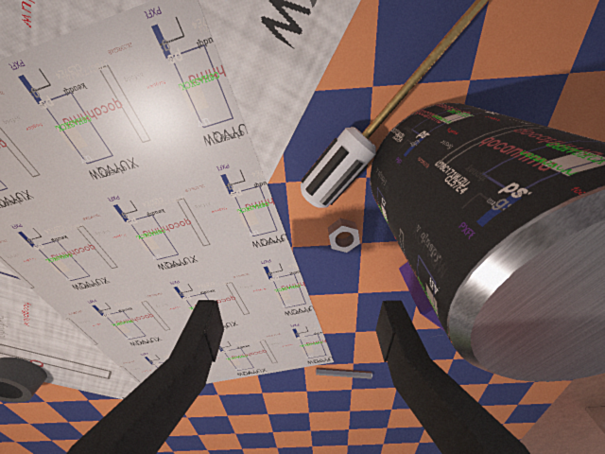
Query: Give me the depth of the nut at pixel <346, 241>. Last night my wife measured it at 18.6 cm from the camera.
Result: 18.6 cm
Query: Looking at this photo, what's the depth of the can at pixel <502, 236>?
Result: 6.4 cm
